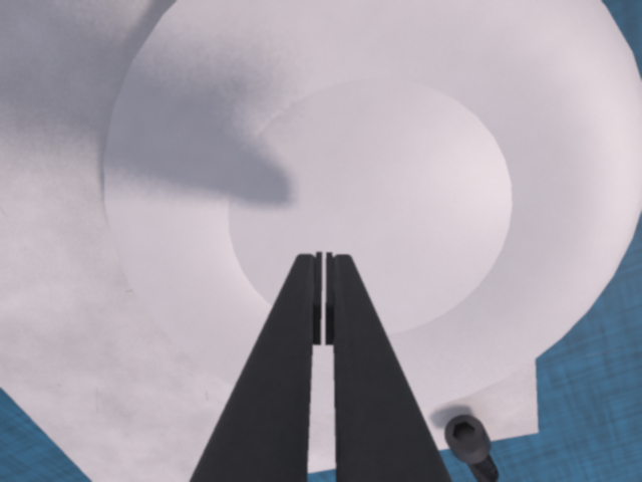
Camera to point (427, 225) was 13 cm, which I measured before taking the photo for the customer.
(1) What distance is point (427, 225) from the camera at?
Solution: No need to estimate: it's 13 cm.
